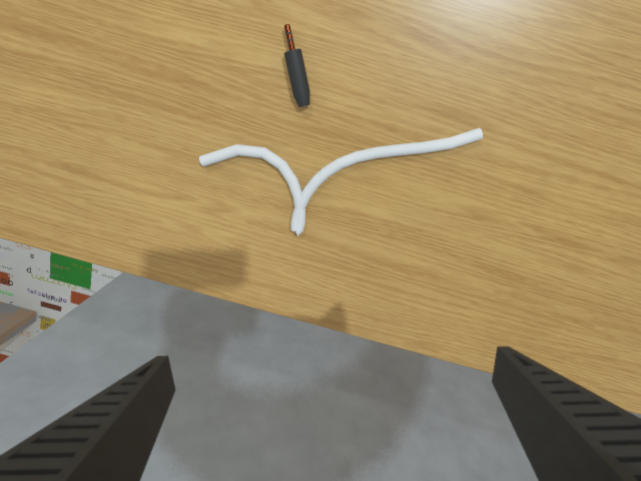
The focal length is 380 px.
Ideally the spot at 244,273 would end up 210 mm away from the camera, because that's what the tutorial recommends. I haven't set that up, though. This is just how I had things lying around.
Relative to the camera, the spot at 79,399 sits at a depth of 560 mm.
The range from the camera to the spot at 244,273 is 274 mm.
